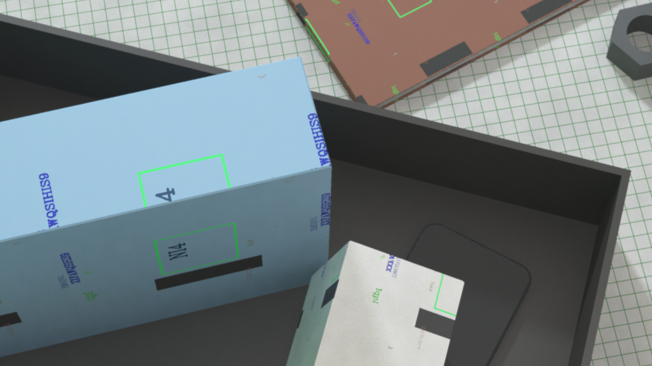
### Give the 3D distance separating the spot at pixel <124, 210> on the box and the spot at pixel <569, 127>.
Around 12.3 in

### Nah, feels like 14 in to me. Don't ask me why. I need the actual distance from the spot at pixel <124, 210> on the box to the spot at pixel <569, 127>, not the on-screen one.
Around 12.3 in

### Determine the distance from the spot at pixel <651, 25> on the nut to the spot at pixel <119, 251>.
Around 14.4 in

